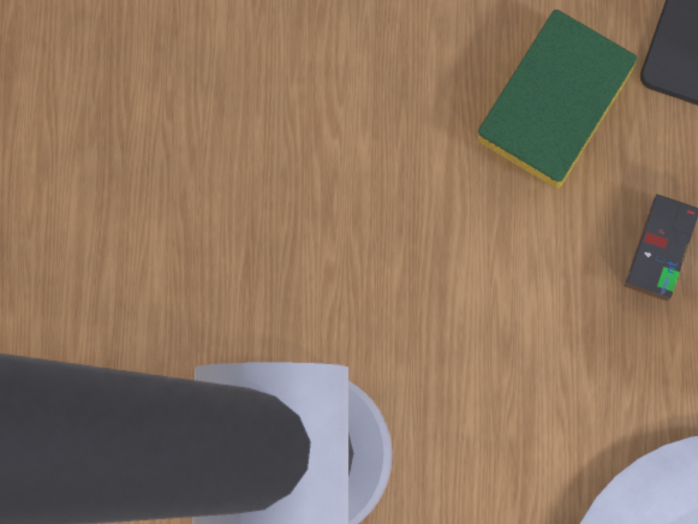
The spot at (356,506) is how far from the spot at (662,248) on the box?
Roughly 0.28 m in a straight line.

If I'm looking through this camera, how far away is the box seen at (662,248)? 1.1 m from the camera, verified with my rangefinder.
According to the information above, 1.1 m.

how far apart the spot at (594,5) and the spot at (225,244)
Straight line: 0.322 m.

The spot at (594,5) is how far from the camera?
The camera is 1.154 m from the spot at (594,5).

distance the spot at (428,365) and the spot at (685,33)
It comes to 0.305 m.

